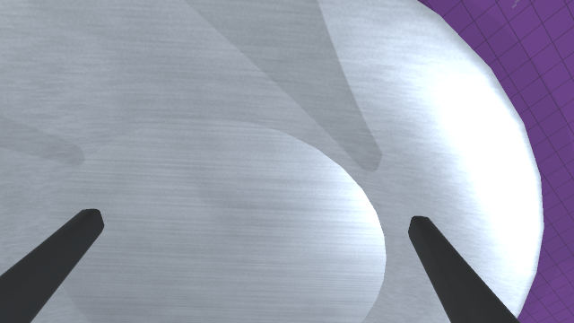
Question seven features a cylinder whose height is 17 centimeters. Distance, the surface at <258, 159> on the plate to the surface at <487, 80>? Approximately 8.1 centimeters
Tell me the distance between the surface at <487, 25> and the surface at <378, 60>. Approximately 4.4 centimeters
